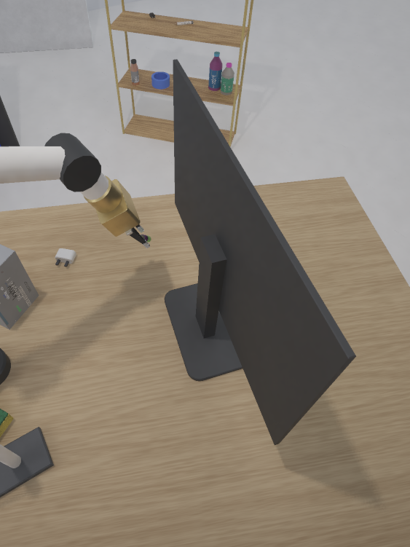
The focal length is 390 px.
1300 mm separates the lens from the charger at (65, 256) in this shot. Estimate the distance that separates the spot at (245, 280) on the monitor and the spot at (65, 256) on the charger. Approximately 748 mm.
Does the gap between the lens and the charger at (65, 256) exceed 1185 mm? Yes.
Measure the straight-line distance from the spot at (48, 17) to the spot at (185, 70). Approximately 1531 mm.
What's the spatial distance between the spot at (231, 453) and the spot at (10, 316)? Approximately 733 mm.
